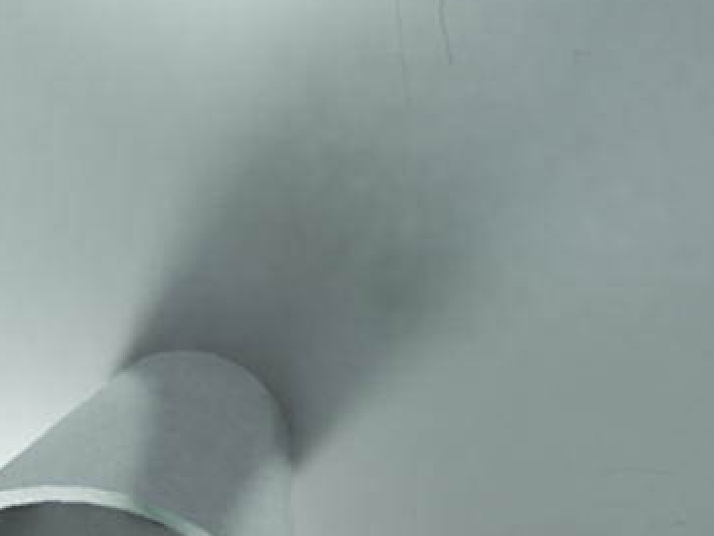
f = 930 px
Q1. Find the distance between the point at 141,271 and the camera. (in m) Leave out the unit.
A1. 0.272

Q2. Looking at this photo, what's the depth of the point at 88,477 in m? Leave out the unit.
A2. 0.173

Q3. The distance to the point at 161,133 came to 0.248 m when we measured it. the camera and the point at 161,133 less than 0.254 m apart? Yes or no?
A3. Yes

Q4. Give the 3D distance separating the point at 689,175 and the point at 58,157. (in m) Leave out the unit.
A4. 0.168

